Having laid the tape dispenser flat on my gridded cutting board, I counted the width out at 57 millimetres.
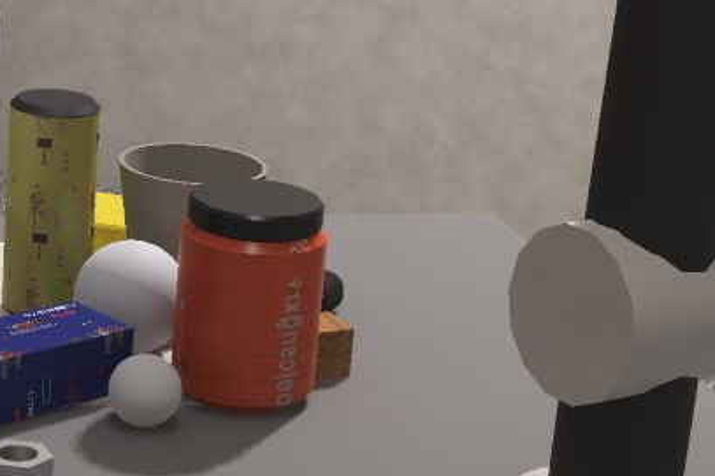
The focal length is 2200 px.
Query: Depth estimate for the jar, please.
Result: 1196 millimetres
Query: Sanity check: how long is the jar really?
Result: 132 millimetres
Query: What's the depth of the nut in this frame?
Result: 1091 millimetres
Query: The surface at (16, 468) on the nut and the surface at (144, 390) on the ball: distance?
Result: 105 millimetres
